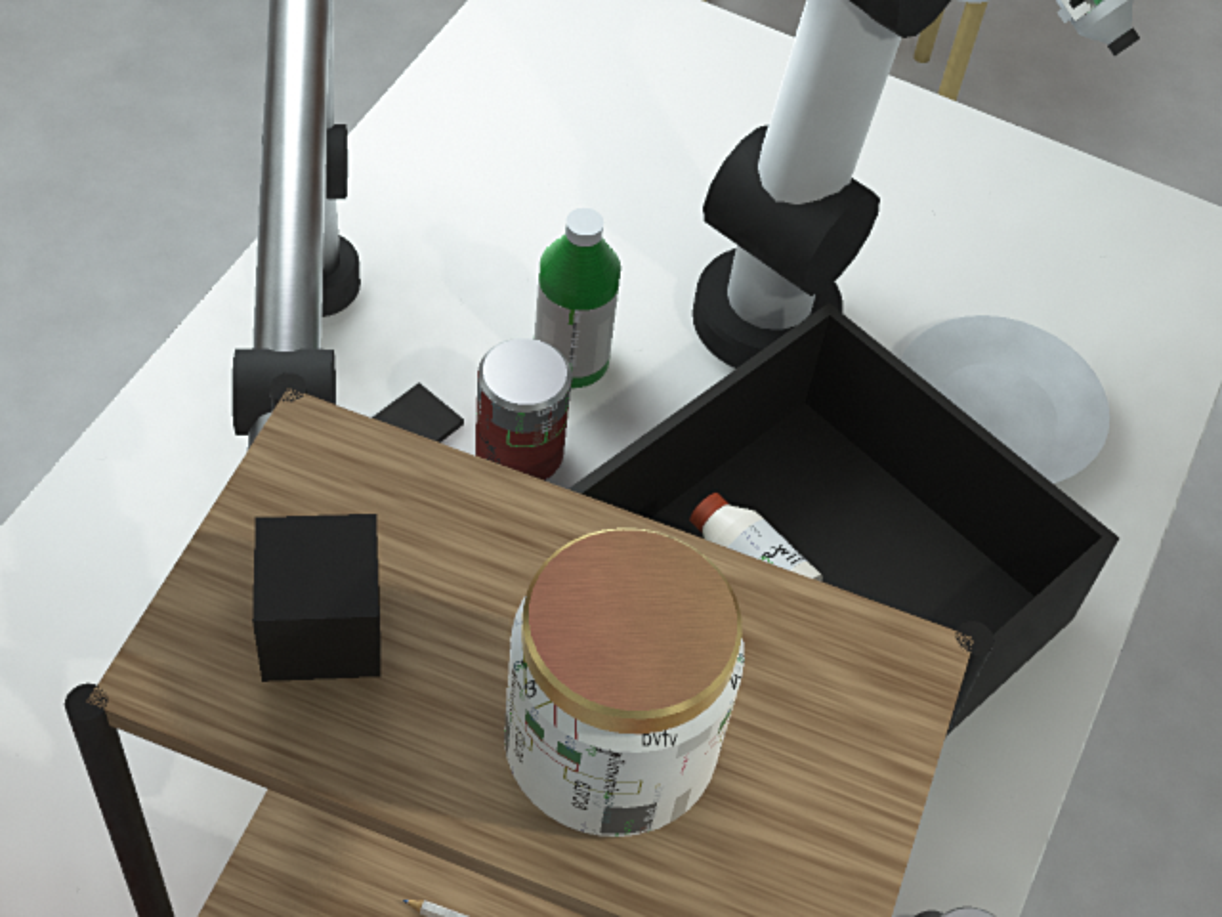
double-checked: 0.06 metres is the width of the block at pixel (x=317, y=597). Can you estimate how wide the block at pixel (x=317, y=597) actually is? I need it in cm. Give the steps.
Physical size = 6.0 cm, as given
Answer: 6.0 cm
